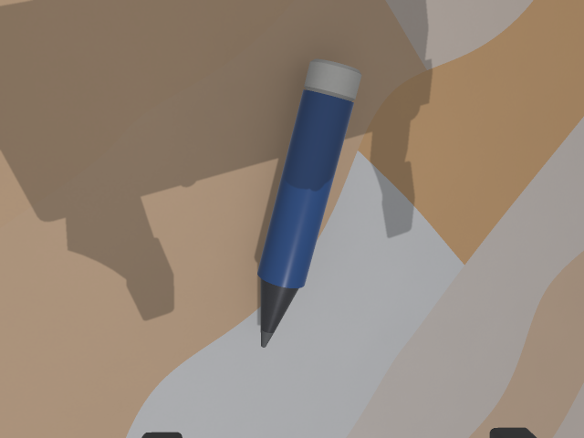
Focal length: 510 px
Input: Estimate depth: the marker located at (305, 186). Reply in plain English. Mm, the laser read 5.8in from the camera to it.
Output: From what you told me, 5.8in.
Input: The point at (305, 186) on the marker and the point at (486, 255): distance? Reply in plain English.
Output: Straight line: 3.7in.
